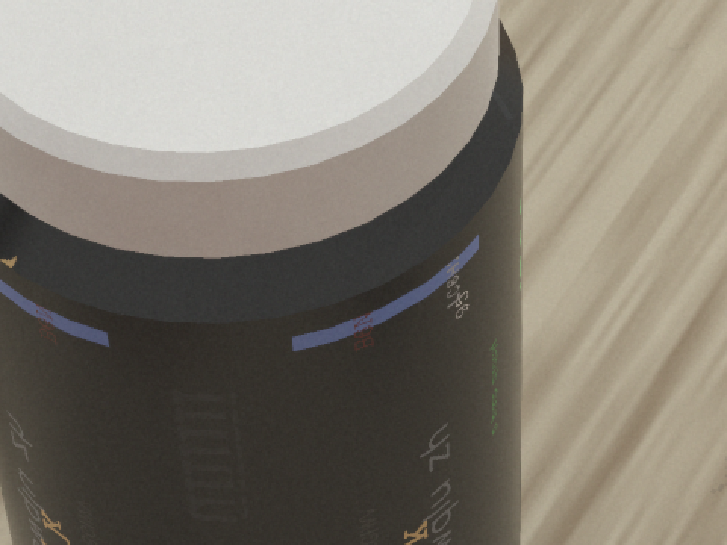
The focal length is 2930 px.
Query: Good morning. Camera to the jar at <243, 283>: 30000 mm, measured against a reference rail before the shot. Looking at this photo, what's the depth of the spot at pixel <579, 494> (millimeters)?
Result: 404 mm.
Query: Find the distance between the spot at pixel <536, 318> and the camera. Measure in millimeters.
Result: 426 mm.
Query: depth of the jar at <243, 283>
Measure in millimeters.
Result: About 296 mm, going by the photo. Is 30000 mm a typo?
